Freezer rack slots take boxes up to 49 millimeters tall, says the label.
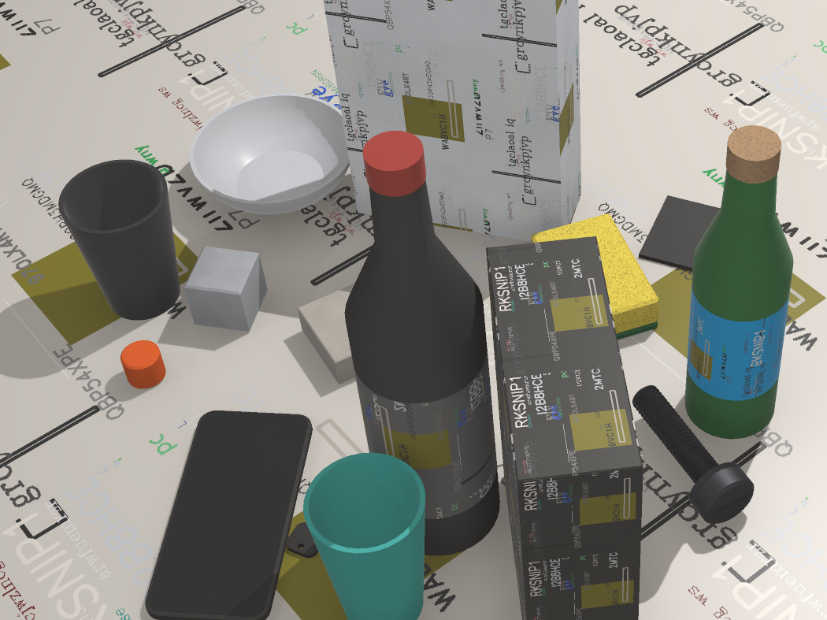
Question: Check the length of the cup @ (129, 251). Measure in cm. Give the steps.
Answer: Distance from the camera ≈ 108.5 cm
Edge pixels: (97, 165), (169, 309)
Span in pixels = √((169 - 97)² + (309 - 165)²) = 161 px
Focal length ≈ 1550 px
Physical span = distance from the camera · span in pixels / focal length = 108.5 · 161 / 1550 = 11.3 cm
